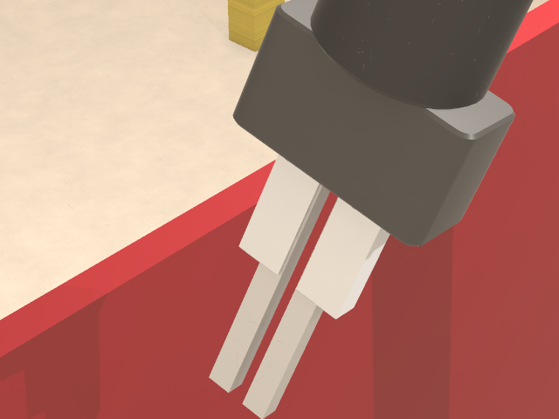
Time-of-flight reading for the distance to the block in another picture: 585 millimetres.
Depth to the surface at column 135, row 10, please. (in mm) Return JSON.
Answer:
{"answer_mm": 3426}
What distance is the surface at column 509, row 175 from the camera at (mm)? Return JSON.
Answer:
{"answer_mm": 951}
